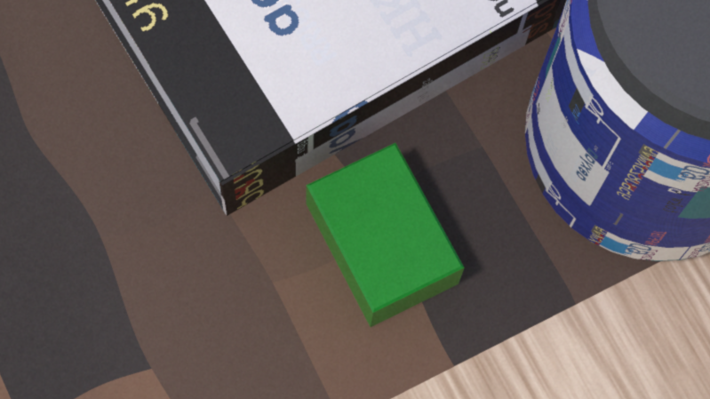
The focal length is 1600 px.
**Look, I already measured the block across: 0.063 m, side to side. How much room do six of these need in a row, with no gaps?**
0.378 m

